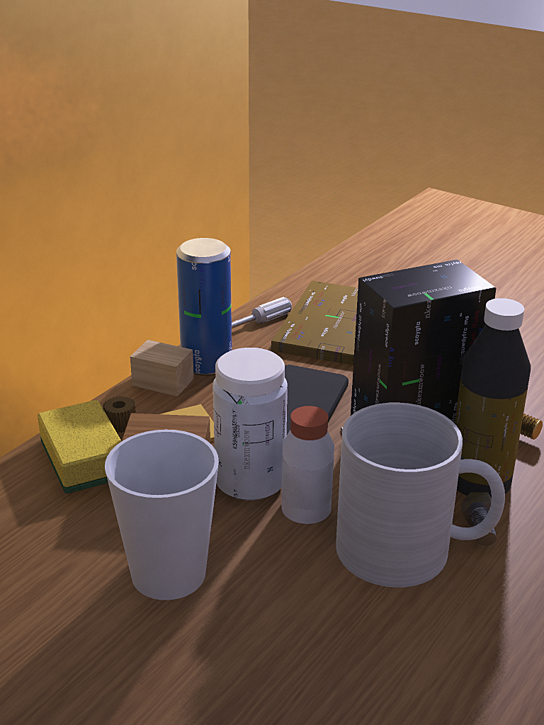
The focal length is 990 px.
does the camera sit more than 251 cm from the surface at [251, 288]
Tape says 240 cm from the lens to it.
No.
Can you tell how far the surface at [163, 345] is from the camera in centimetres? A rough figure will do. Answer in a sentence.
It's 93 cm away.
